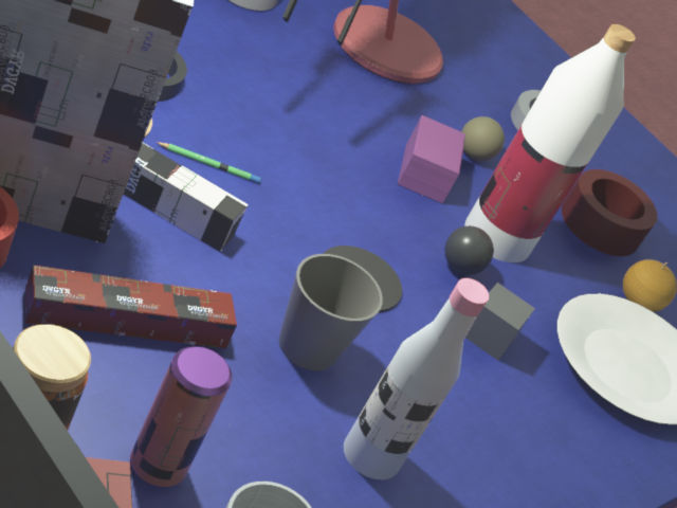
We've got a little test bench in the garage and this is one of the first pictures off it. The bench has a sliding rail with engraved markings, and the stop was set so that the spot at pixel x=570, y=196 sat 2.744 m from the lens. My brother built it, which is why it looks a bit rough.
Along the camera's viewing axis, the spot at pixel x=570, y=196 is 2.744 m out.
